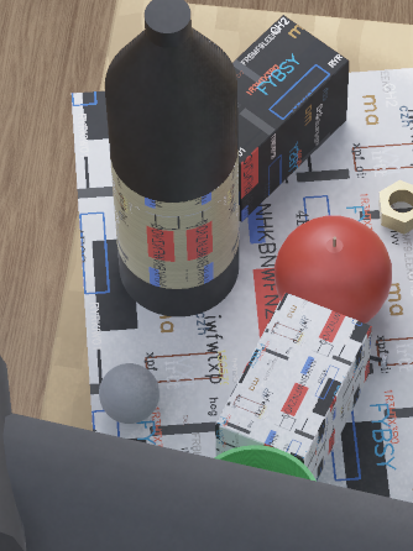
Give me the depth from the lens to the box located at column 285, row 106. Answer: 2.08 m.
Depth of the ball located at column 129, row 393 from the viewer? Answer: 2 m.
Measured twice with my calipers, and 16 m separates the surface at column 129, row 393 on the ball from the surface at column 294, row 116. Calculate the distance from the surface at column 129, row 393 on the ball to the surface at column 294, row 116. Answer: That 16 m doesn't fit this picture. I'd estimate 0.24 m.
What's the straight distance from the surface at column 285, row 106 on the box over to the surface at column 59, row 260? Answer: 0.96 m.
